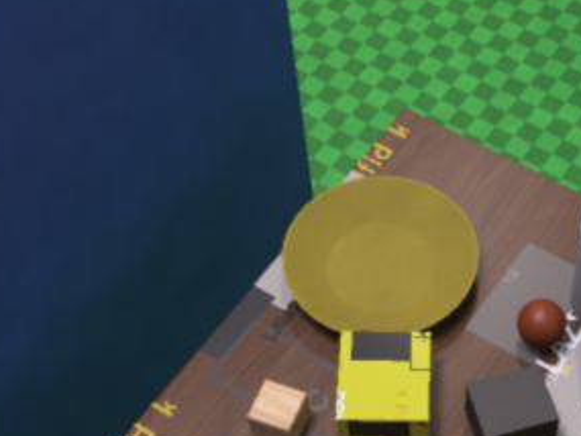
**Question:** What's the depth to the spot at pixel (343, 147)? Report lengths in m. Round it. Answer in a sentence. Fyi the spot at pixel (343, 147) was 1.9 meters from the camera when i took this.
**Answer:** The camera sees the spot at pixel (343, 147) at a depth of 1.9 meters.

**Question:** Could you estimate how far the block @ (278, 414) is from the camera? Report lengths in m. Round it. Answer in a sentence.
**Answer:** The block @ (278, 414) has a depth from the camera of 0.91 meters.

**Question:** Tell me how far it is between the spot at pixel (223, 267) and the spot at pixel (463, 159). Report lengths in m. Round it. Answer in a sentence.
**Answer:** Between the spot at pixel (223, 267) and the spot at pixel (463, 159), the distance is 0.29 meters.

